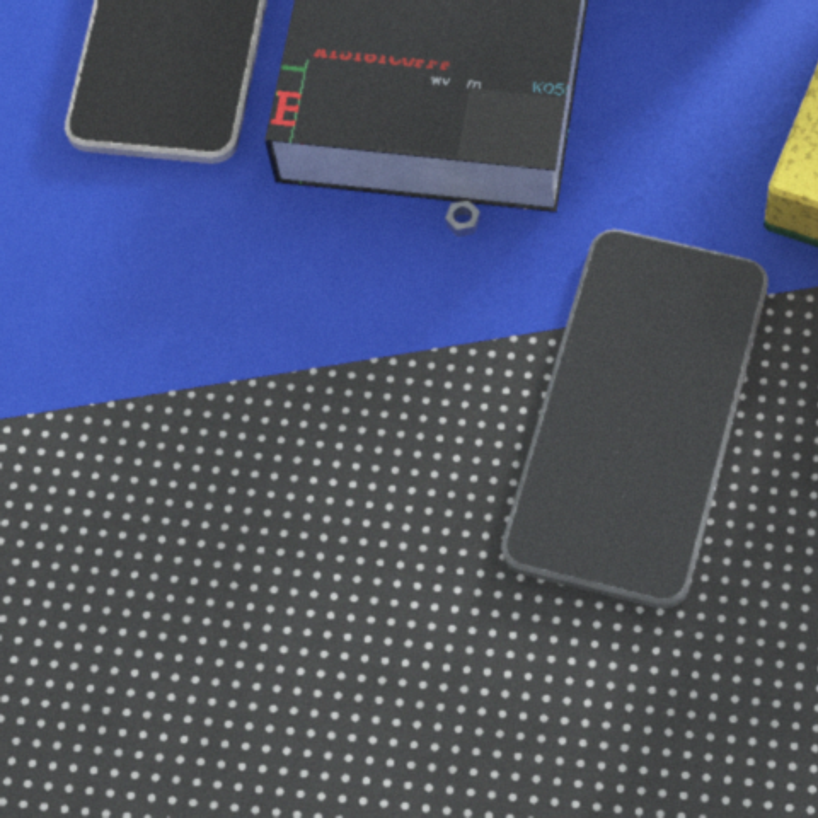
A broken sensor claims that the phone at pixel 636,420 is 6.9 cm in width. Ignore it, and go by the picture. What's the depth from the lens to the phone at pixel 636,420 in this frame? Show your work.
Physical span ≈ 7.5 cm
Edge pixels: (547, 394), (726, 440)
Span in pixels = √((726 − 547)² + (440 − 394)²) = 185 px
Focal length ≈ 2310 px
Distance from the camera = focal length × physical span ÷ span in pixels = 2310 × 7.5 ÷ 185 = 93.6 cm
